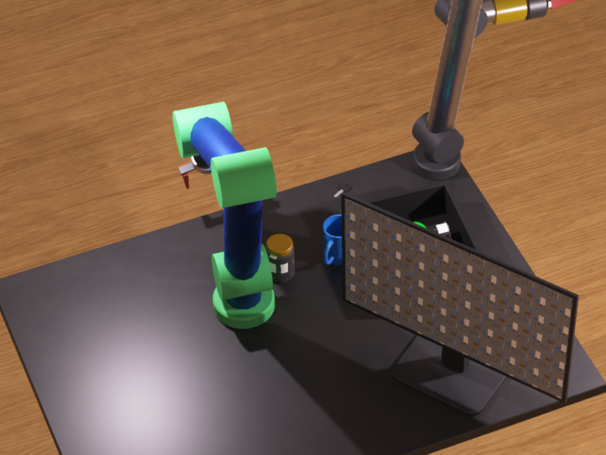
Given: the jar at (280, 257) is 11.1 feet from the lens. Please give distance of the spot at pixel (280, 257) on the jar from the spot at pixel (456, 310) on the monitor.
around 1.1 feet
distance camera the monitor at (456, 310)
around 10.4 feet
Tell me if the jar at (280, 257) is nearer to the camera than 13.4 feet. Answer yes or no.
yes
